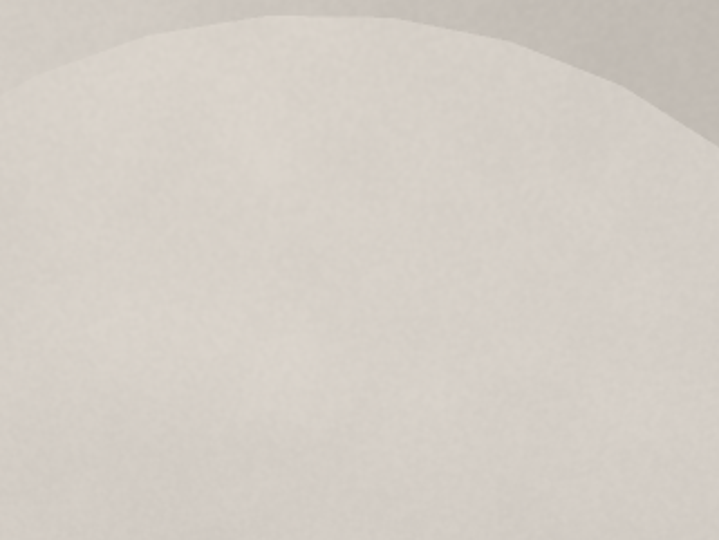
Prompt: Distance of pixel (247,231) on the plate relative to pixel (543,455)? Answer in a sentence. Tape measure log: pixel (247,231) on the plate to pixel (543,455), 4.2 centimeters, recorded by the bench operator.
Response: The vector from pixel (247,231) on the plate to pixel (543,455) has a length of 4.2 centimeters.

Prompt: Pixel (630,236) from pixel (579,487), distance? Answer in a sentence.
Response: The direct distance between pixel (630,236) and pixel (579,487) works out to 2.9 centimeters.

